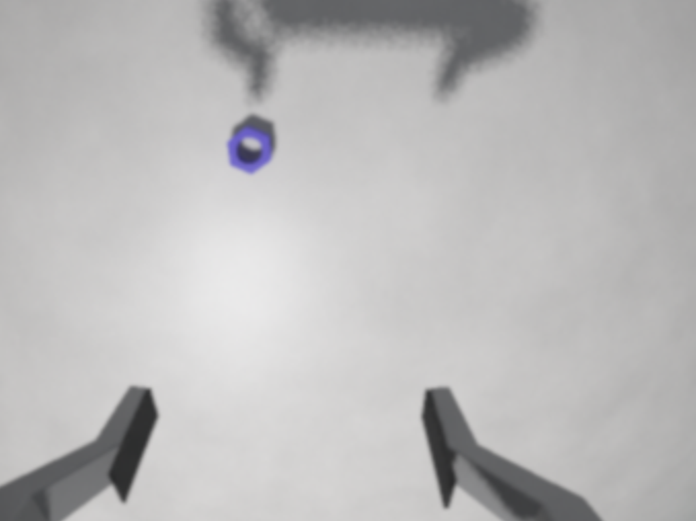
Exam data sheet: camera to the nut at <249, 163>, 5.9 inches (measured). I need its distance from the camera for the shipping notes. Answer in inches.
5.9 inches
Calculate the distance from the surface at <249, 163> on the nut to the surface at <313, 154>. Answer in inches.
0.9 inches
